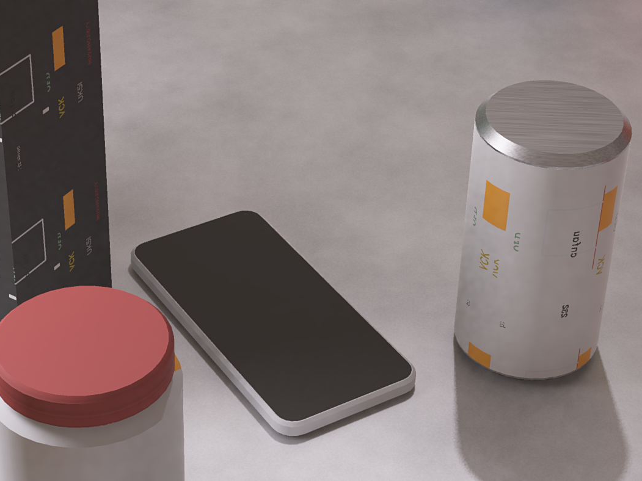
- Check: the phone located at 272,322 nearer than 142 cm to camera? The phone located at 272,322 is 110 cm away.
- Yes
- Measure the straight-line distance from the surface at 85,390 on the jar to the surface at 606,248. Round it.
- Approx. 35 cm
